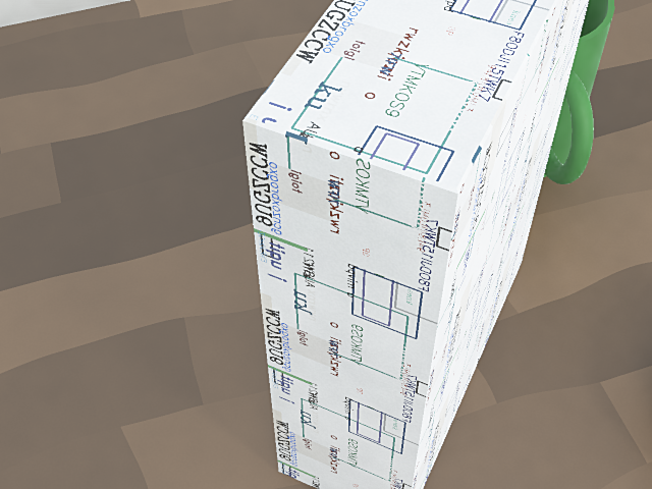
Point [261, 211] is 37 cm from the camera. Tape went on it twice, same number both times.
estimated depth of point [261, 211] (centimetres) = 37
